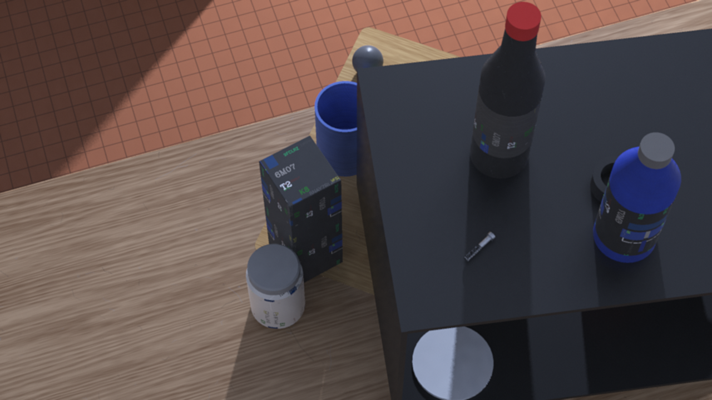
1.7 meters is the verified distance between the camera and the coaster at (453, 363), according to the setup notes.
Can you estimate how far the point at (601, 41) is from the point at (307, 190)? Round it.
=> 0.4 meters
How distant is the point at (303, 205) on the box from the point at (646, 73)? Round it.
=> 0.4 meters
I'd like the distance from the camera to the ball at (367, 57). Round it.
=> 1.9 meters
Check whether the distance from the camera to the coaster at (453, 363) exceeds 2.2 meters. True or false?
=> false
